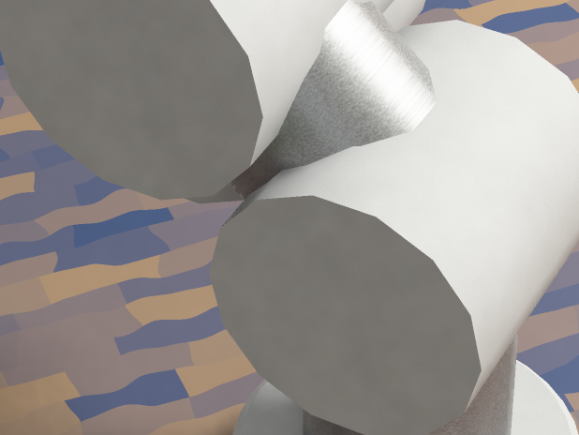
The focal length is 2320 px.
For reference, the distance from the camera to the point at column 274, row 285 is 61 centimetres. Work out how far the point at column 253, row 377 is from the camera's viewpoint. roughly 75 centimetres
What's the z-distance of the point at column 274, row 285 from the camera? 61 centimetres
